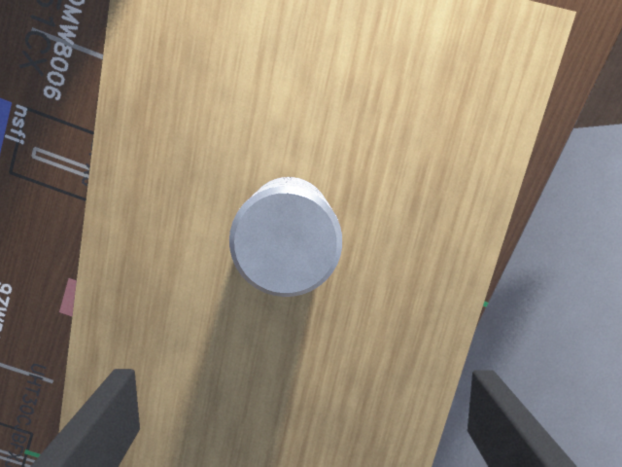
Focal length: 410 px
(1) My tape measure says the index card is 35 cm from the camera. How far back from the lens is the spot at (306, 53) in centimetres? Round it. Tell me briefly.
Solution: Somewhere near 34 cm.
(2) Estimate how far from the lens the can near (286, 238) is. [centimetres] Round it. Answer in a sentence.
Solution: It's about 26 cm away.
